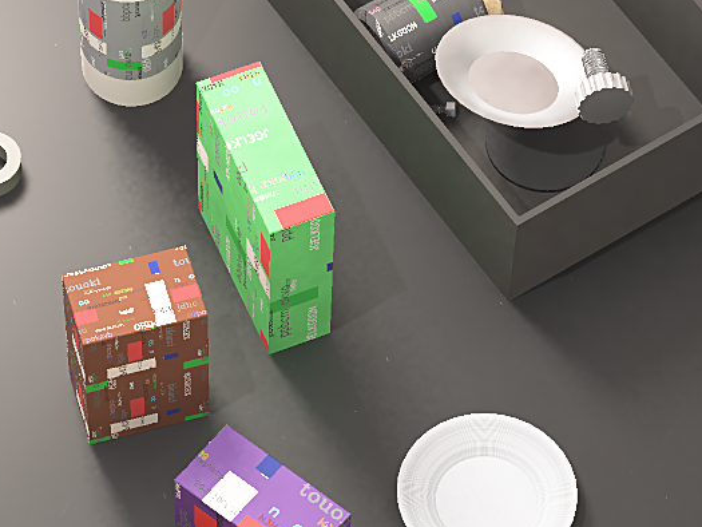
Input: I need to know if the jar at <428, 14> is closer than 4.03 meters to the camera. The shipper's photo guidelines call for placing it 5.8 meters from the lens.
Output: yes
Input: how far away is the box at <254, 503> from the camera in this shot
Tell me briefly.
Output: The box at <254, 503> sits about 3.01 meters away.
